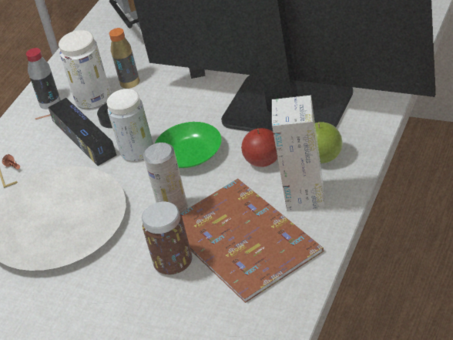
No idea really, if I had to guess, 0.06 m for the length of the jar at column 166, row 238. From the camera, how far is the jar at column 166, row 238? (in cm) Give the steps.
Actual size: about 12.0 cm
Edge pixels: (157, 203), (175, 273)
Apparent size = sqrt((175 - 157)^2 + (273 - 203)^2) = 72 px
Focal length: about 1010 px
Depth = focal length * actual size / apparent size = 1010 * 12.0 / 72 = 168.3 cm
